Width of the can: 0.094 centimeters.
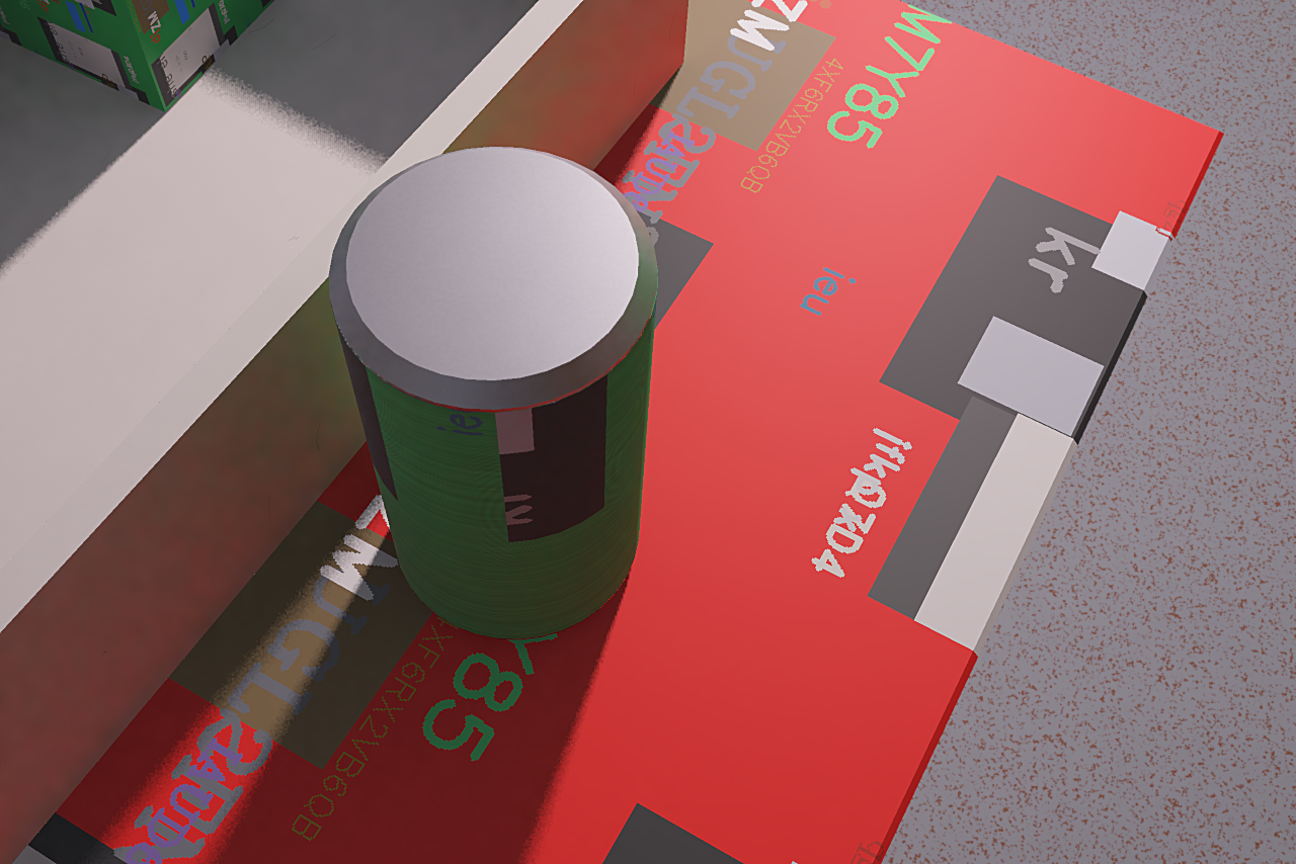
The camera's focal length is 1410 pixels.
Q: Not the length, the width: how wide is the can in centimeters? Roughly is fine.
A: I think there's been a mix-up: it looks like 6 centimeters, not 0.094 centimeters.
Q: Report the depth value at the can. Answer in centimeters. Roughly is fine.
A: 27 centimeters
